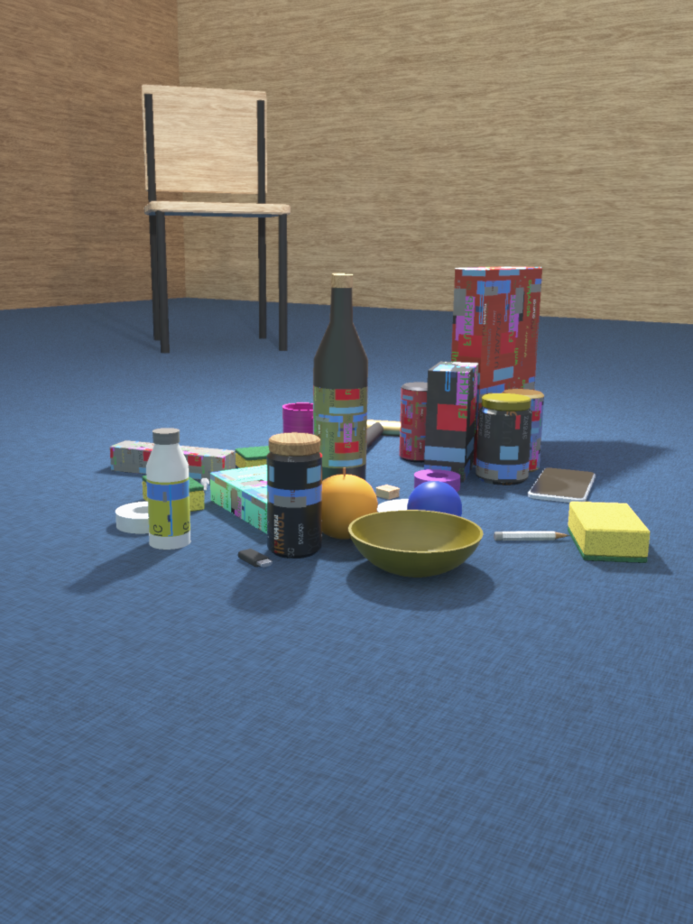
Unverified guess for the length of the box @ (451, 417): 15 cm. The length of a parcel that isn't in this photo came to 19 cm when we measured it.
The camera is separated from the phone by 125 cm.
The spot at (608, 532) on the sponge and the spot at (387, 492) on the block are 33 cm apart.
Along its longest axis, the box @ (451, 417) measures 16 cm.
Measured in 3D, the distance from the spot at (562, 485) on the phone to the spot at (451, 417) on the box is 19 cm.
